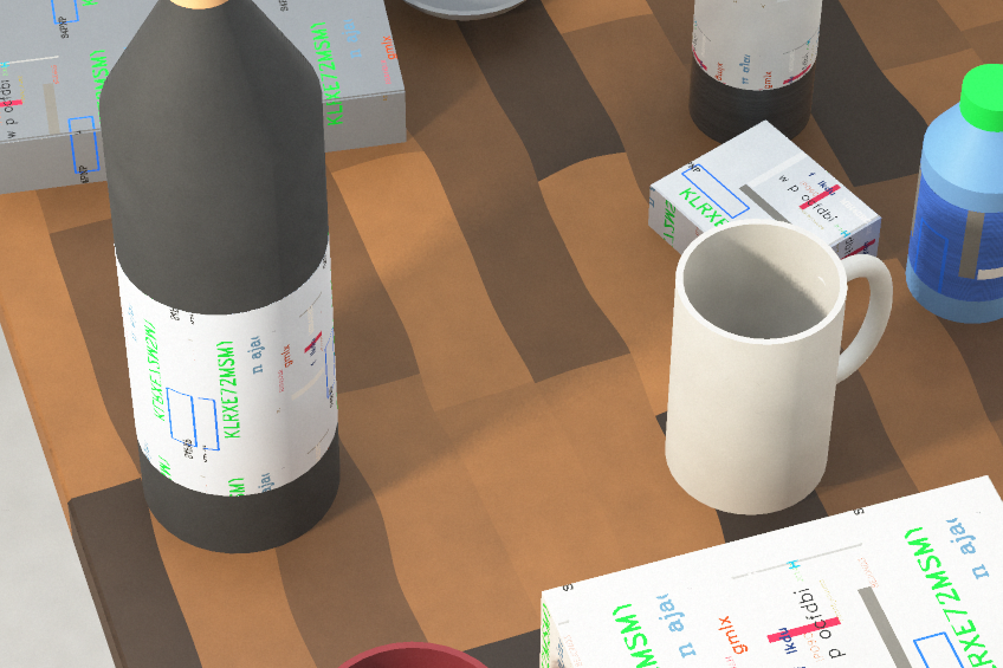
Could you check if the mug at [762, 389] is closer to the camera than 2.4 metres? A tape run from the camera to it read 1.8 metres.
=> Yes
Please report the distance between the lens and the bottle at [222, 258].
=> That's 1.7 metres.
